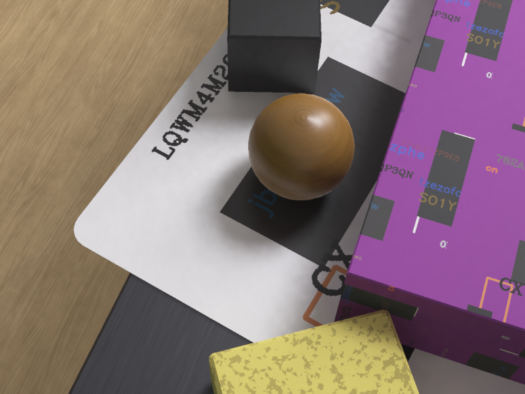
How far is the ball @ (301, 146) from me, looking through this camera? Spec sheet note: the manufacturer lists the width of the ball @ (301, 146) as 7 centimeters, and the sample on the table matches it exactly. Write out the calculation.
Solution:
Real span = 7.0 cm (as stated)
Edges: (250, 130), (351, 163)
Span in the image = √((351 − 250)² + (163 − 130)²) = 106 px
Focal length ≈ 880 px
Depth = focal length × real span / span in the image = 880 × 7.0 / 106 = 58.1 cm
